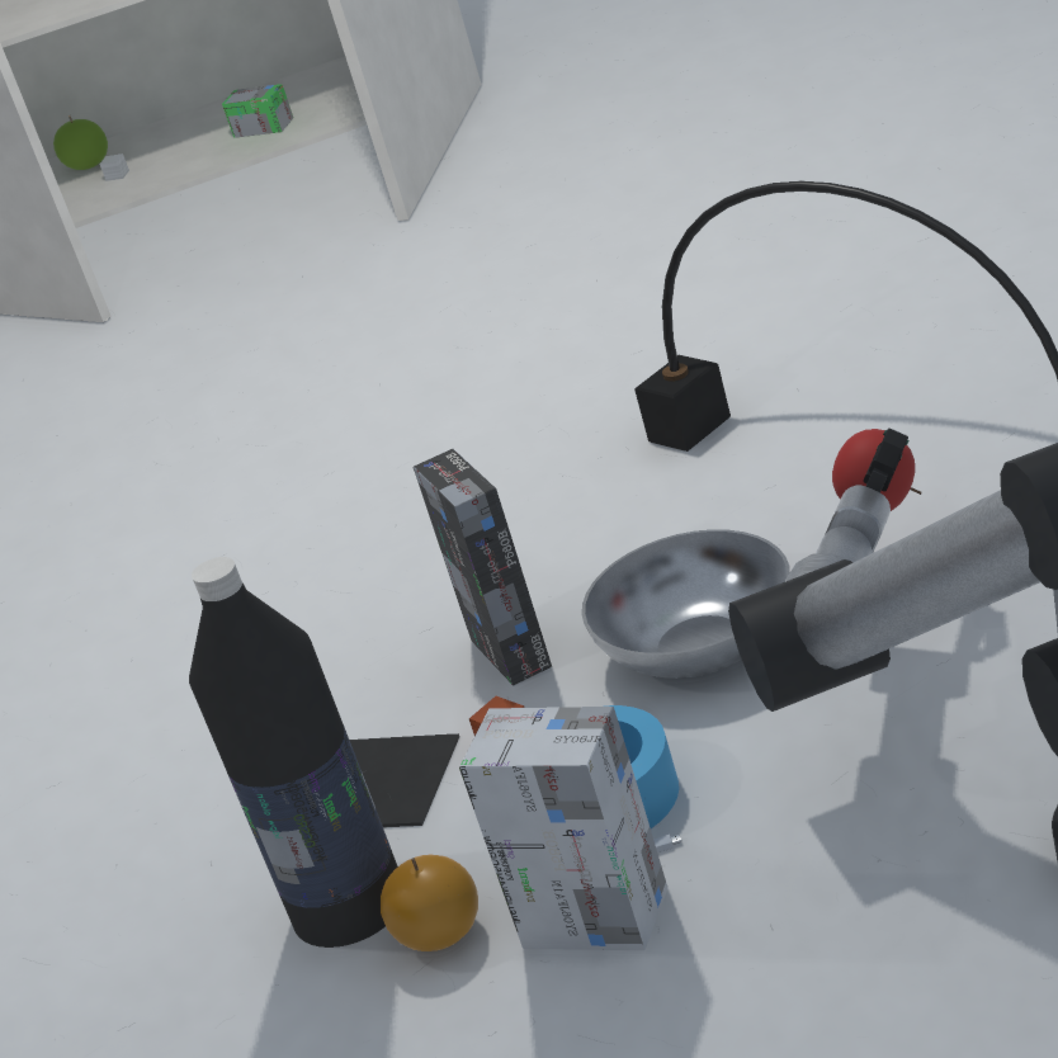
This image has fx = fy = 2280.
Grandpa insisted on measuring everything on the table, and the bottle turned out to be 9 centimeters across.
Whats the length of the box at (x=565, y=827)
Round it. 19 centimeters.
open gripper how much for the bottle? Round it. That's given as 9 centimeters.
